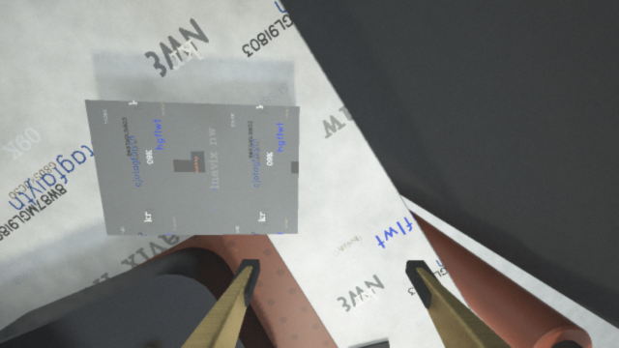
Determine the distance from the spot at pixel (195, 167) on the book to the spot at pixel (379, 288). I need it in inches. about 10.3 inches
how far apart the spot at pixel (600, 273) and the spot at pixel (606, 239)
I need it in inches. about 2.8 inches
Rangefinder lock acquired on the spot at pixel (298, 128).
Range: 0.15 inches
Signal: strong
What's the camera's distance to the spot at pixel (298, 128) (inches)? 0.15 inches can't be right. It looks like about 8.1 inches.
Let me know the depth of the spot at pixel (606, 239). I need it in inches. about 9 inches
